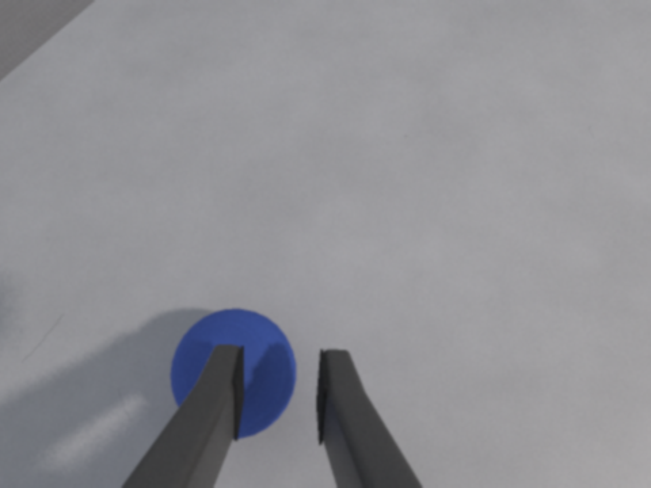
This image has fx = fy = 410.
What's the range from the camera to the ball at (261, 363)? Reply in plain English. The range from the camera to the ball at (261, 363) is 0.123 meters.
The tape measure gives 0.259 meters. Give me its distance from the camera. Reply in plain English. The distance between the lens and the ball at (261, 363) is 0.259 meters.
